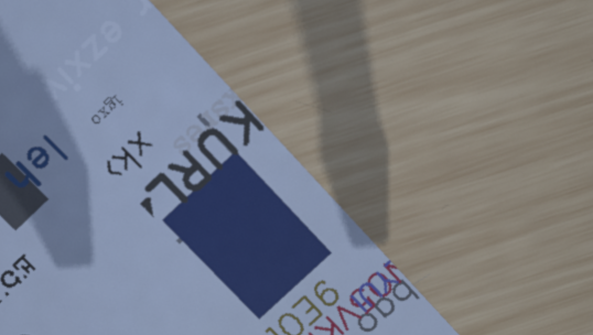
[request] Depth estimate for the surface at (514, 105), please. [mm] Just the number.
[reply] 166
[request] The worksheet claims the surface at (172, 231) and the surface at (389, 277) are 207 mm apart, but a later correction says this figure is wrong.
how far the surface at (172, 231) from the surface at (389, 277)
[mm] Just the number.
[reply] 60
